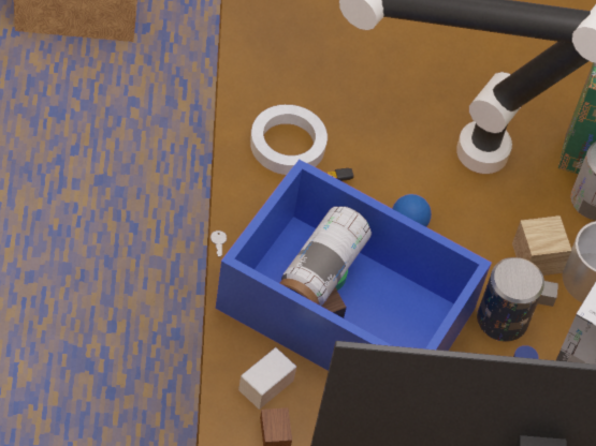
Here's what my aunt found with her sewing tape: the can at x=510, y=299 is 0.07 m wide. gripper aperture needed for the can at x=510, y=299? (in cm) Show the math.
Physical size = 7.0 cm (given)
No estimate is needed, so the answer is 7.0 cm.
